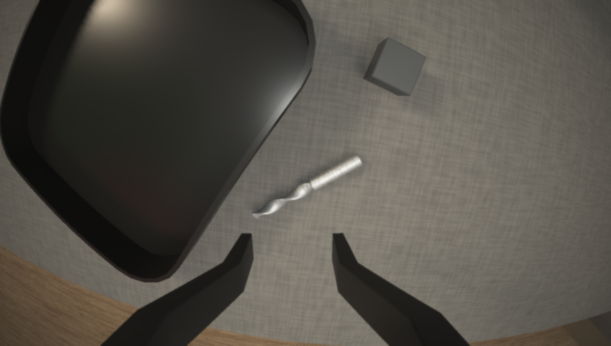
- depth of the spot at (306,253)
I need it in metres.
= 0.235
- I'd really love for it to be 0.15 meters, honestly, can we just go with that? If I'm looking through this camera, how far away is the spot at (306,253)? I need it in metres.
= 0.235
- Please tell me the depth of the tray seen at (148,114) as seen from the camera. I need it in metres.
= 0.204
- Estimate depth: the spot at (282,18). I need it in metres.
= 0.186
